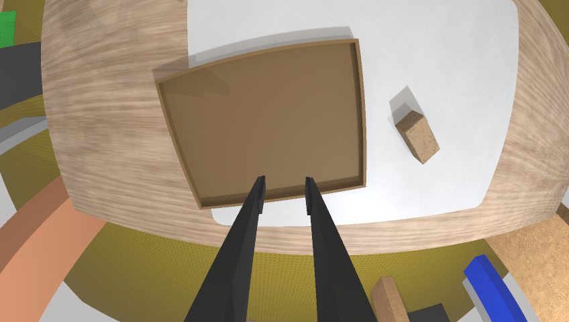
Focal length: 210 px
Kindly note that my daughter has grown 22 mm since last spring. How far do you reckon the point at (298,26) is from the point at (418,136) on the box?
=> 192 mm
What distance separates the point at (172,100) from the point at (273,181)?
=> 170 mm
